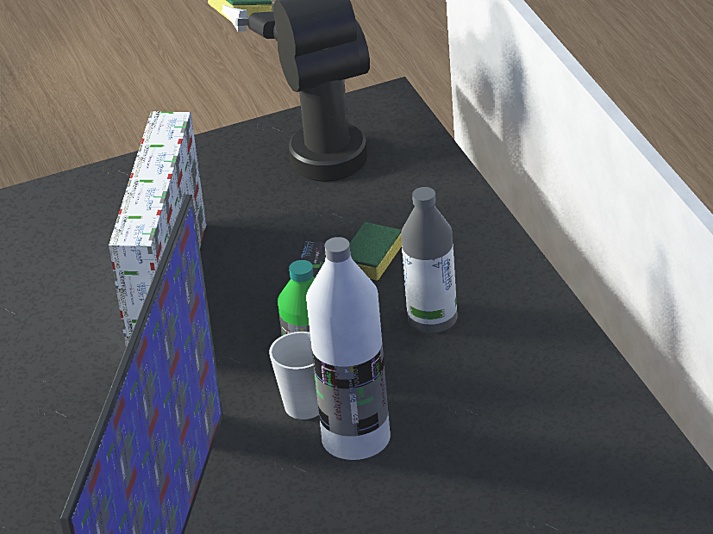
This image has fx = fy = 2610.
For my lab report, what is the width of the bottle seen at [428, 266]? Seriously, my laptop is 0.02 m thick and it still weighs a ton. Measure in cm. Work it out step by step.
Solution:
Distance from the camera ~ 344.5 cm
Opposite edges: (403, 261), (452, 258)
Apparent size = sqrt((452 - 403)**2 + (261 - 258)**2) = 49 px
Actual size = distance from the camera * apparent size / focal length = 344.5 * 49 / 2610 = 6.5 cm
